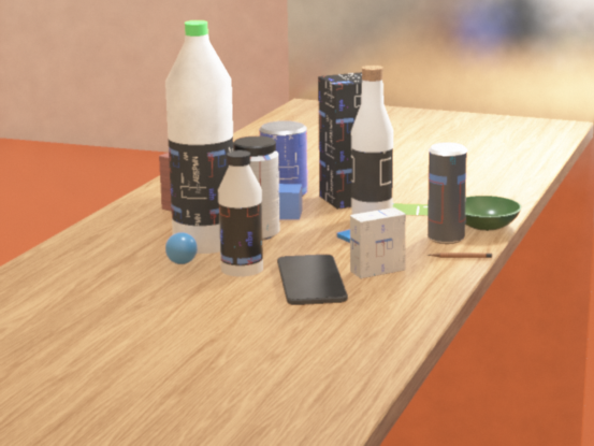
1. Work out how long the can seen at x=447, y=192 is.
0.14m or so.
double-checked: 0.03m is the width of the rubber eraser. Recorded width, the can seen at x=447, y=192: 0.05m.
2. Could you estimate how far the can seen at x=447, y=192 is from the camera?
That's 1.68m.
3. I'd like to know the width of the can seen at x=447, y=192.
0.05m wide.
